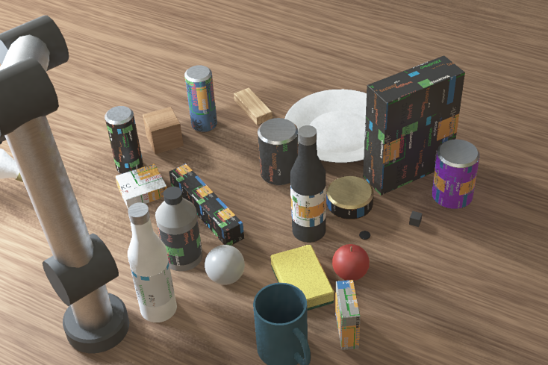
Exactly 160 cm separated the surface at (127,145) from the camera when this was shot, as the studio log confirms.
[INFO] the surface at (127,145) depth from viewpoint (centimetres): 160
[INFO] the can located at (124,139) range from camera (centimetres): 158.7
